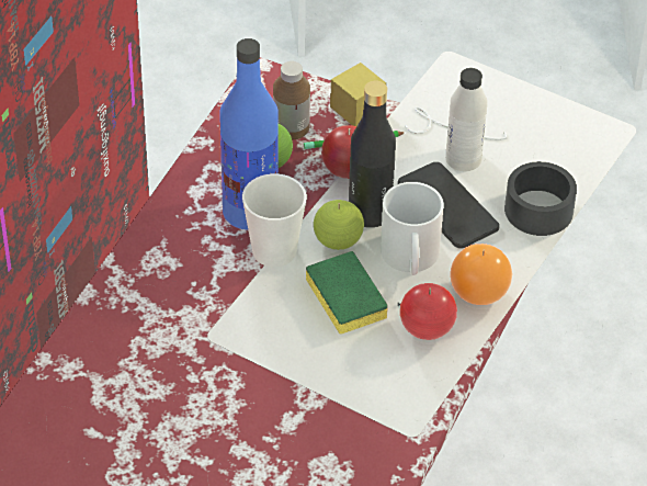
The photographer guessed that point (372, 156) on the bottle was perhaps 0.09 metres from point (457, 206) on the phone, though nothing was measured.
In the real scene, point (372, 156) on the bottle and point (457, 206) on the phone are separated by 0.18 metres, point to point.
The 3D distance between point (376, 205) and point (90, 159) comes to 0.55 metres.
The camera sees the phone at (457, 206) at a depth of 2.91 metres.
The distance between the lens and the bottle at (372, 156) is 2.79 metres.
